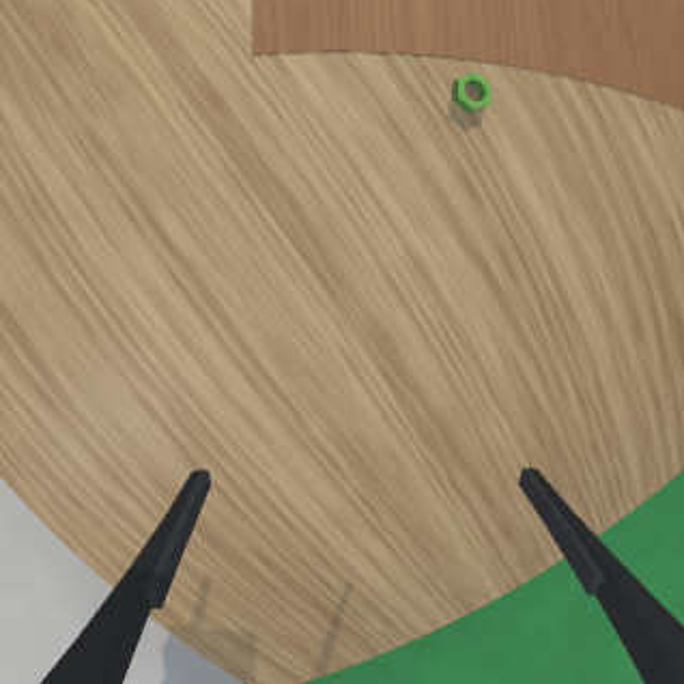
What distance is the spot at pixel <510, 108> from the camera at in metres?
~0.185 metres.
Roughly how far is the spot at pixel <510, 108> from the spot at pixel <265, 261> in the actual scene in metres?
~0.138 metres.
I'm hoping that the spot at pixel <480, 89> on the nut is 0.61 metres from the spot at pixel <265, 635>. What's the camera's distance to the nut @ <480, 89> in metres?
~0.178 metres.
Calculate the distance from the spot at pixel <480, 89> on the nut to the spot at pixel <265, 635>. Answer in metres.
~0.359 metres.
